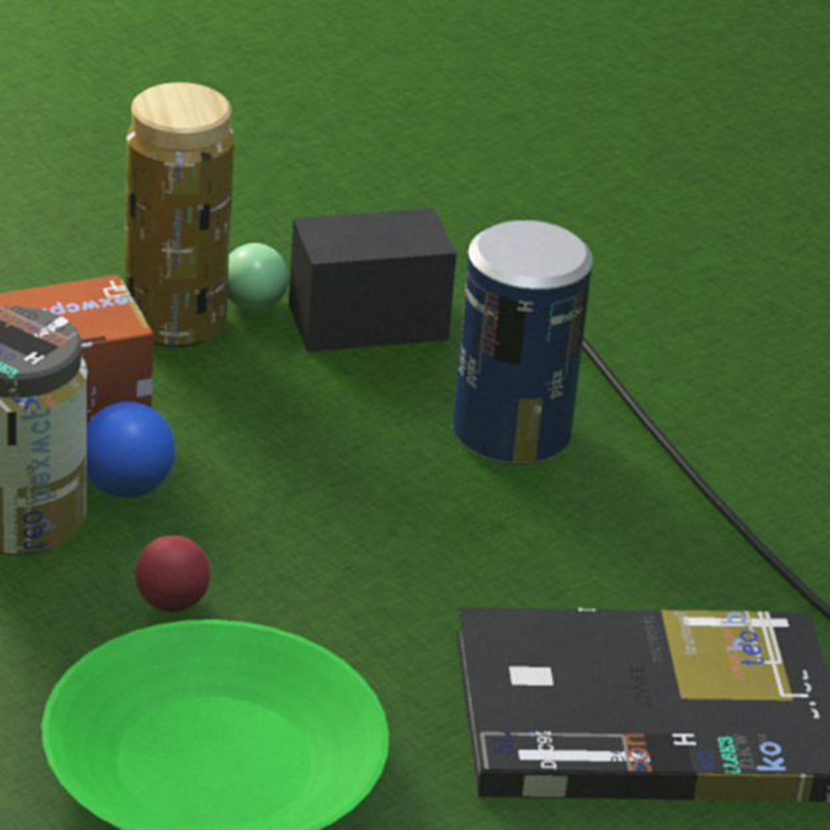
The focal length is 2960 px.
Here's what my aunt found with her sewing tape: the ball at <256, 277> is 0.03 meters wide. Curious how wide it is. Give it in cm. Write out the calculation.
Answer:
Physical span = 3.0 cm (your figure)
There's nothing to calculate: the width is 3.0 cm.
